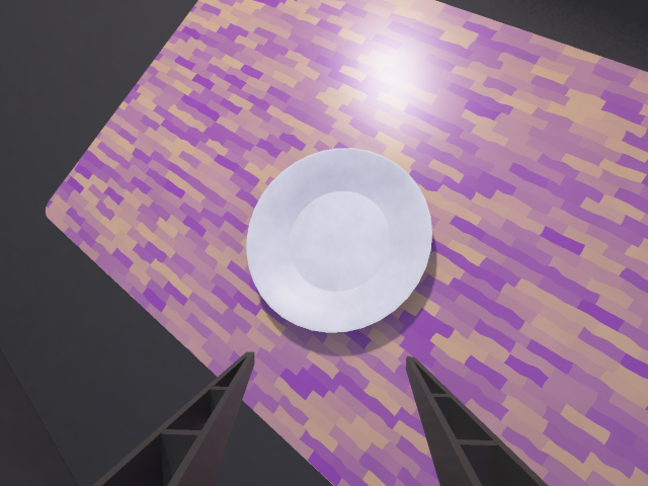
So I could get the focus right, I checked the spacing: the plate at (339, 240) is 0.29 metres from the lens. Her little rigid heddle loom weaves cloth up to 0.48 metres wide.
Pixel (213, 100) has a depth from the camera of 0.36 metres.
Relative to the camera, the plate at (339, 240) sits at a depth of 0.29 metres.
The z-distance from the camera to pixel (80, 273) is 0.35 metres.
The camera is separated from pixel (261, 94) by 0.35 metres.
